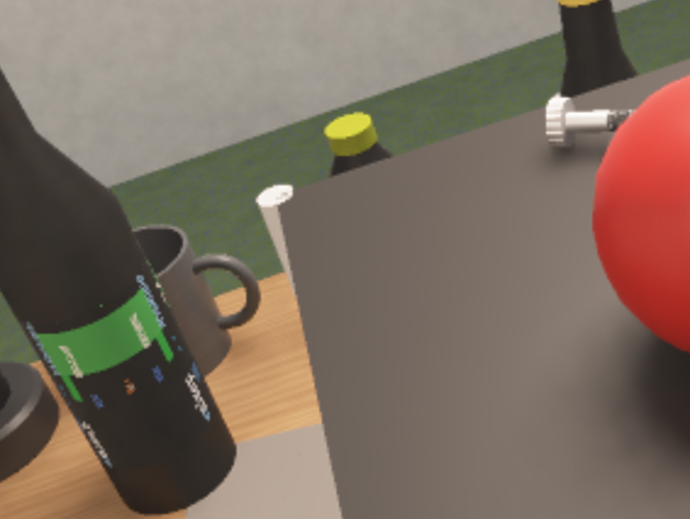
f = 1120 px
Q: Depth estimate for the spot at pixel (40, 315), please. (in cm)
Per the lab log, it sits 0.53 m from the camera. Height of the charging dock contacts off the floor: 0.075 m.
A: 53 cm
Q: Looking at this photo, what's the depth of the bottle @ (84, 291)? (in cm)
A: roughly 52.5 cm
